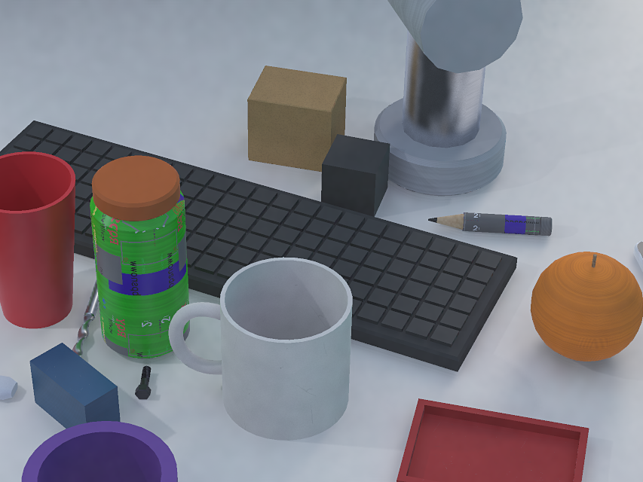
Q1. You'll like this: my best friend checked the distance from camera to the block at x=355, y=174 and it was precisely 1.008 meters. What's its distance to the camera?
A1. Using the given value, 1.008 meters.

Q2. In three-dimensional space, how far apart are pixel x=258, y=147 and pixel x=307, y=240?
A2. I get 0.109 meters.

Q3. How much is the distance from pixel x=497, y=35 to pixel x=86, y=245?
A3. 0.289 meters

